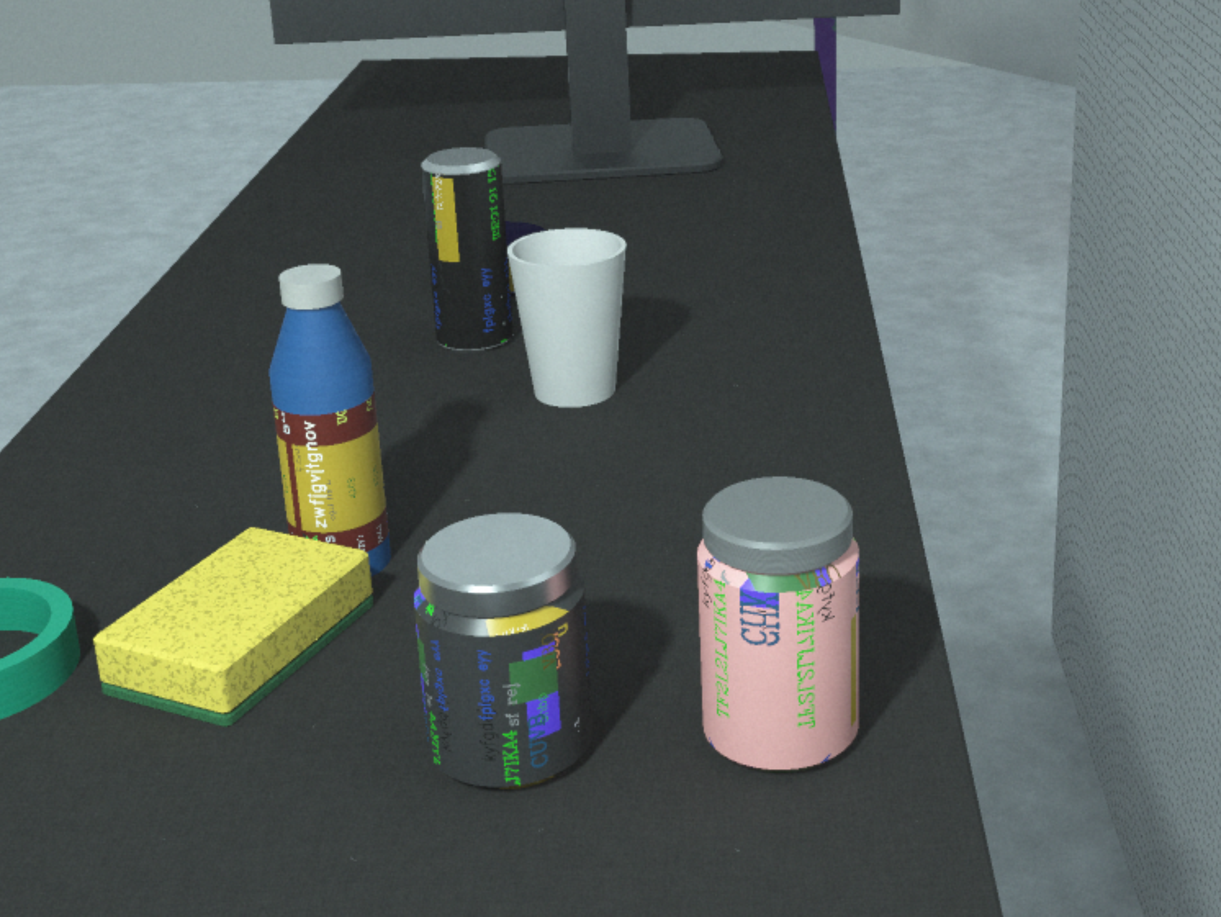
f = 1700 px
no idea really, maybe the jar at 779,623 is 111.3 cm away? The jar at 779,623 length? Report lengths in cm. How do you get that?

Depth ≈ 72.1 cm
Endpoints: (778, 477), (778, 772)
Span in the image = 772 − 477 = 295 px
Actual span = depth × span in the image / focal length = 72.1 × 295 / 1700 = 12.5 cm
